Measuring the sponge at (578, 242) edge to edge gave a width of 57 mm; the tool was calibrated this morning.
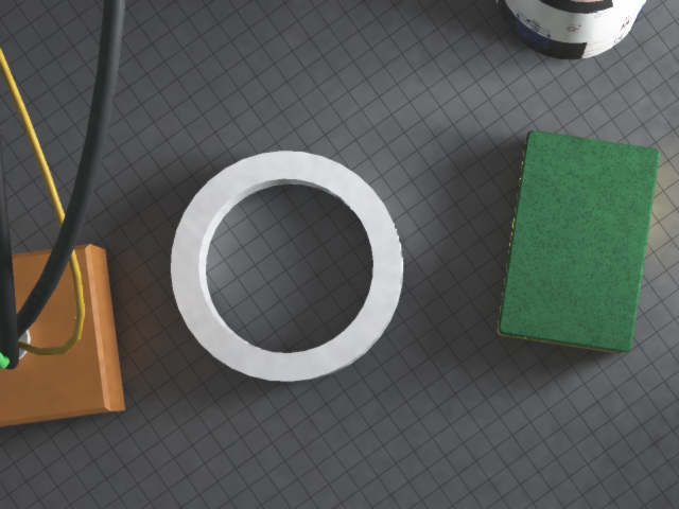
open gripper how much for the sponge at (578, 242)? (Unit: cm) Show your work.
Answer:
Real span = 5.7 cm (from the question)
No estimate is needed, so the answer is 5.7 cm.
